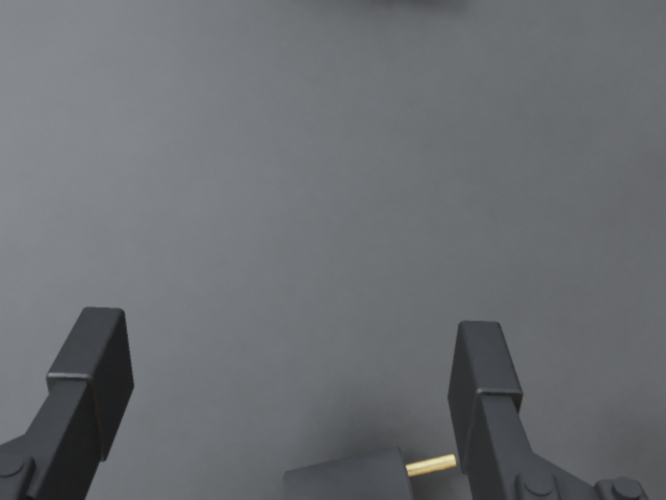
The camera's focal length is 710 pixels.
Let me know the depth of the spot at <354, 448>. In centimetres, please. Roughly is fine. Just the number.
24
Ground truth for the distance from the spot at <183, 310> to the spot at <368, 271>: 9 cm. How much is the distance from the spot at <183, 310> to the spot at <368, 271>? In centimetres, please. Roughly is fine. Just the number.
9
